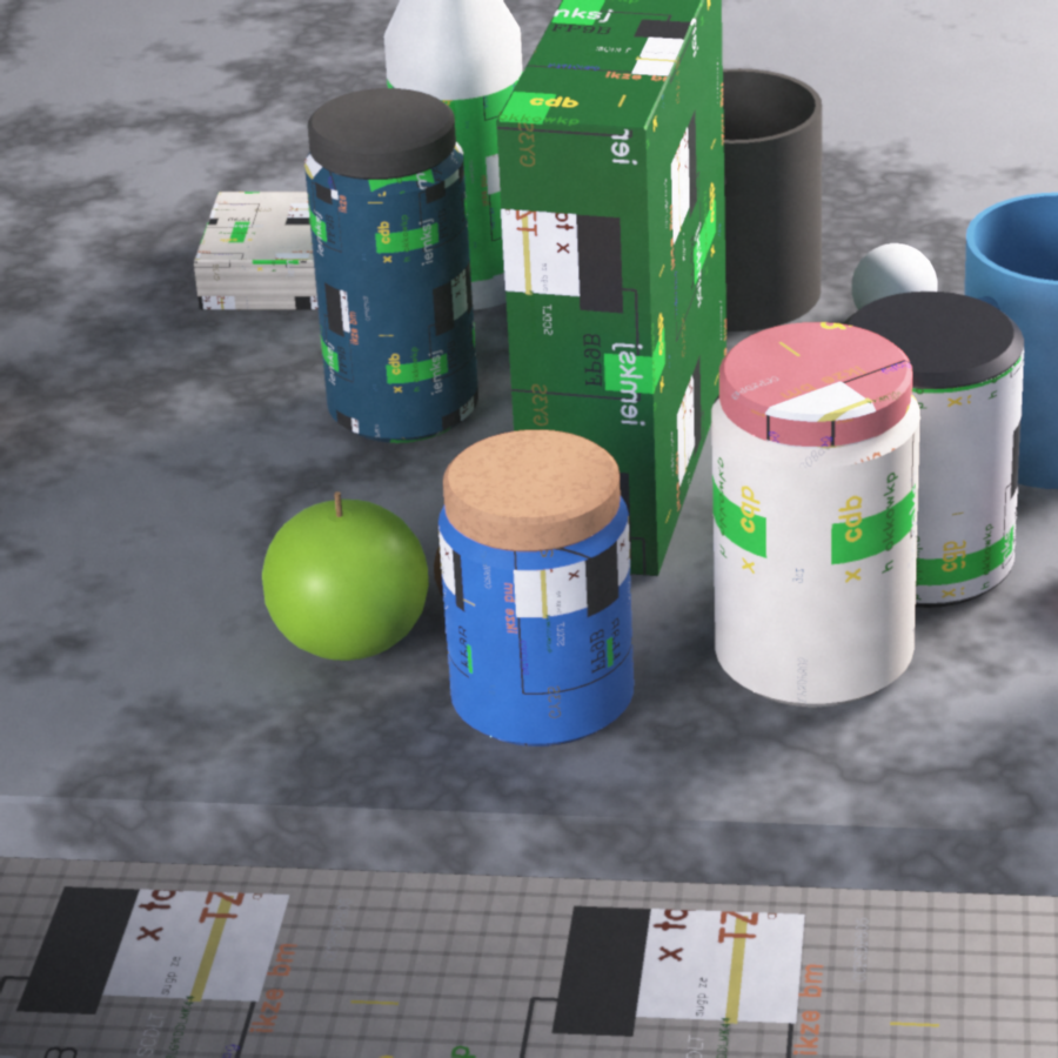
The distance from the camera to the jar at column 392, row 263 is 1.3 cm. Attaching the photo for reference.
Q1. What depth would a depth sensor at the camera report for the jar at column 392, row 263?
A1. That 1.3 cm doesn't fit this picture. I'd estimate 1.3 meters.

